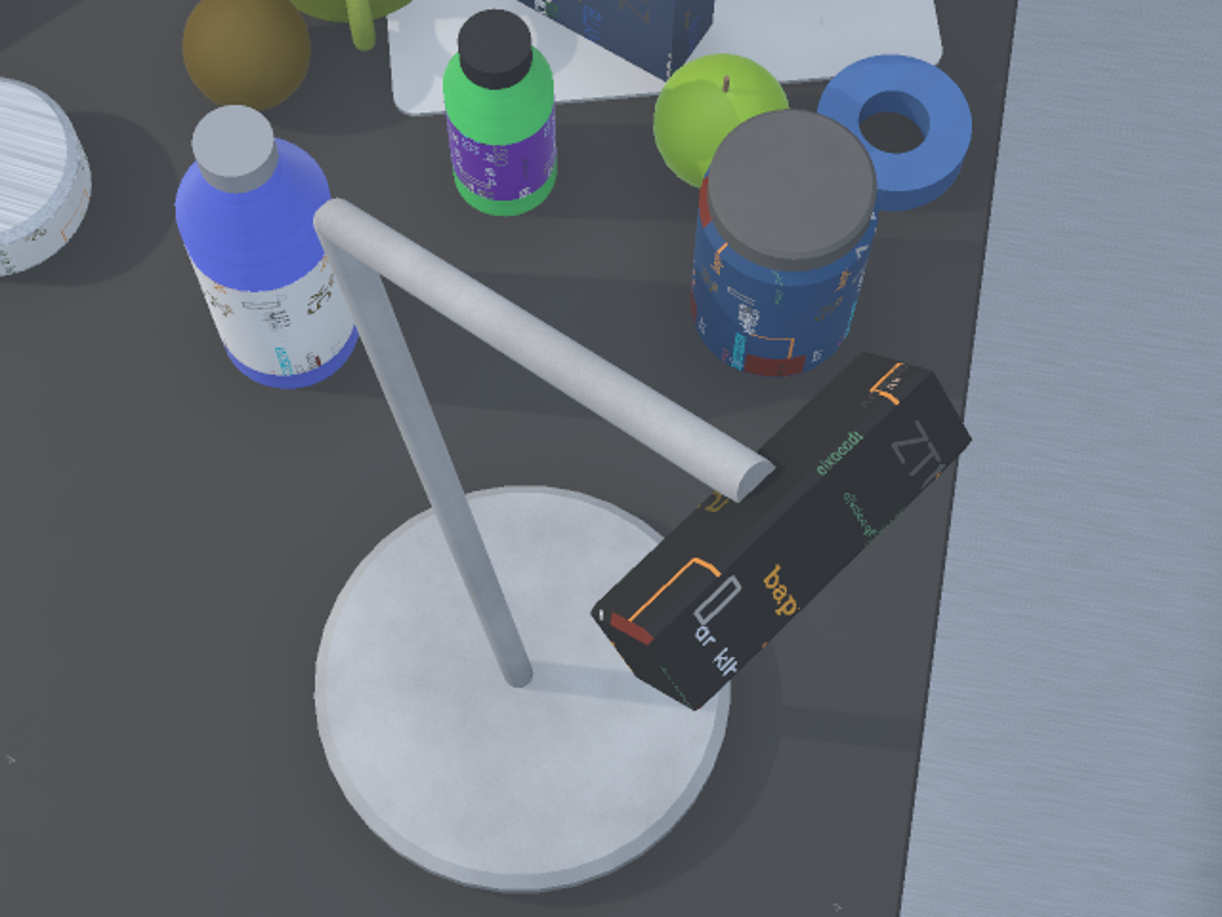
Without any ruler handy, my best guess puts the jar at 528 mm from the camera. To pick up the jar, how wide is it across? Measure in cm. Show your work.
Depth ≈ 87.4 cm
Edges: (695, 235), (868, 251)
Span in the image = √((868 - 695)² + (251 - 235)²) = 174 px
Focal length ≈ 2200 px
True span = depth × span in the image / focal length = 87.4 × 174 / 2200 = 6.9 cm
